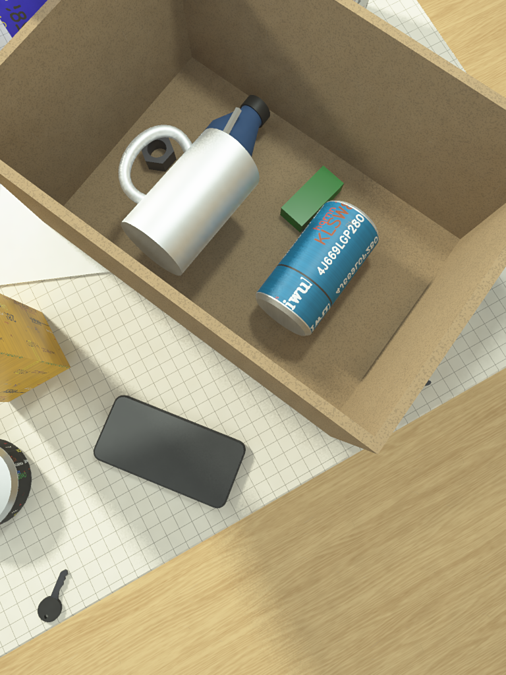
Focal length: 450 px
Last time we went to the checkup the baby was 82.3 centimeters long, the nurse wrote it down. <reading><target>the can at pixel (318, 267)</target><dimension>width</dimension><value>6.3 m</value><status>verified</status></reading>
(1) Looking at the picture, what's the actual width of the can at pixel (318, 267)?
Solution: Roughly 6.3 centimeters. The 6.3 m figure must have the wrong number or unit.
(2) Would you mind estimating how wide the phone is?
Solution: Looks like 6.7 centimeters.
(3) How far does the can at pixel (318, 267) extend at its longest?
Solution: It's 12.9 centimeters long.
